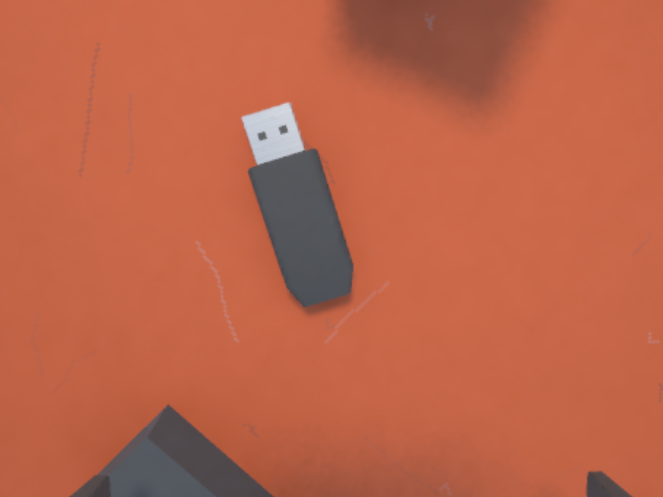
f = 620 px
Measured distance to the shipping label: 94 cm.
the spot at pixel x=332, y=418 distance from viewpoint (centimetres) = 16.8
